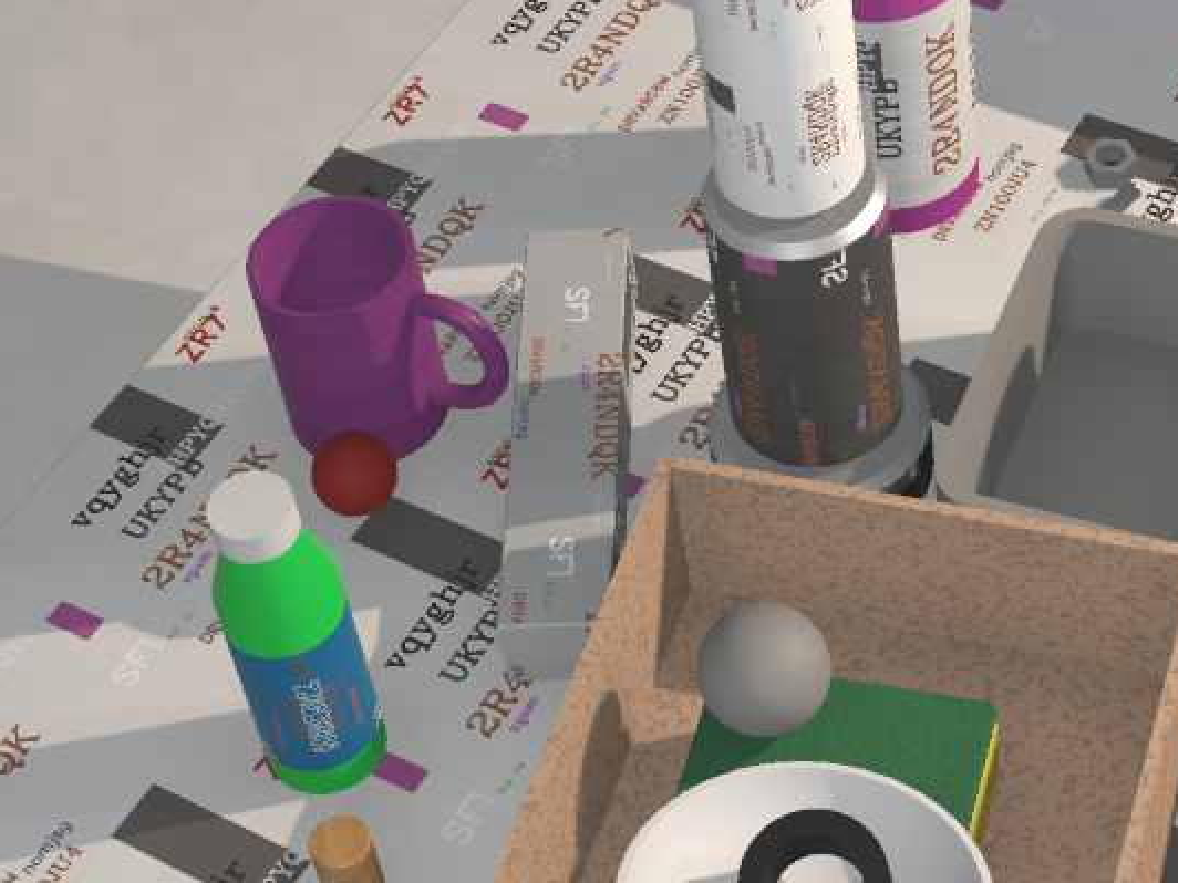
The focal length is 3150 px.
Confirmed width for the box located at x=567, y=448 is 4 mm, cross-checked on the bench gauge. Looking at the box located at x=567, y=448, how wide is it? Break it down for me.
4 mm can't be right, so I'll go by the picture.
Distance from the camera ≈ 120.4 cm
Edges: (509, 450), (626, 459)
Size in pixels = √((626 - 509)² + (459 - 450)²) = 117 px
Real size = distance from the camera × size in pixels / focal length = 120.4 × 117 / 3150 = 4.5 cm
